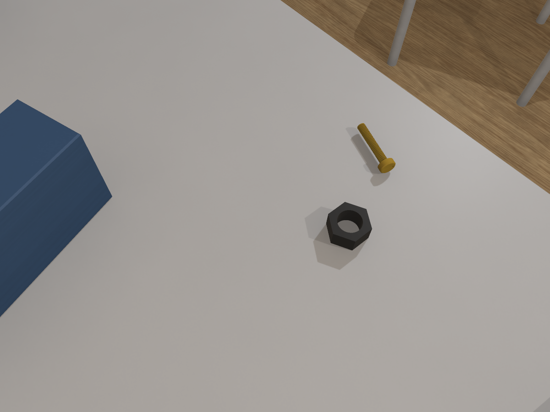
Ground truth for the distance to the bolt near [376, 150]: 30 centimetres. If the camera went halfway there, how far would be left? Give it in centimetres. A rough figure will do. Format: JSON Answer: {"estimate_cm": 15}
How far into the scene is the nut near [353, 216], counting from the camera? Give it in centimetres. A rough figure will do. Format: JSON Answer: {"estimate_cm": 28}
